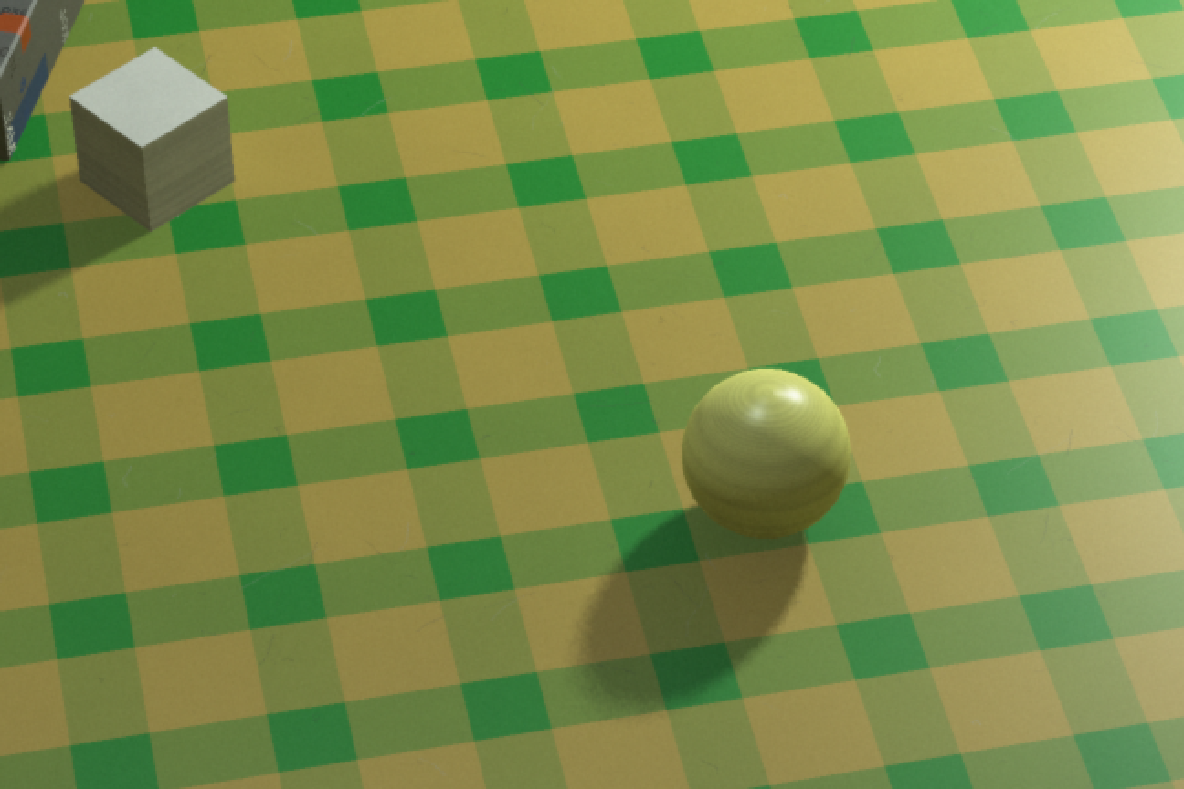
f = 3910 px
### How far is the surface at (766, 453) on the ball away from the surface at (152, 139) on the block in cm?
19.1

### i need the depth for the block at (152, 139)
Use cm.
98

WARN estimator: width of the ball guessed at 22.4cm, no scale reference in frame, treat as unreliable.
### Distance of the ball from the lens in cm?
89.8

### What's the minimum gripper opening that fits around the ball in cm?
3.9

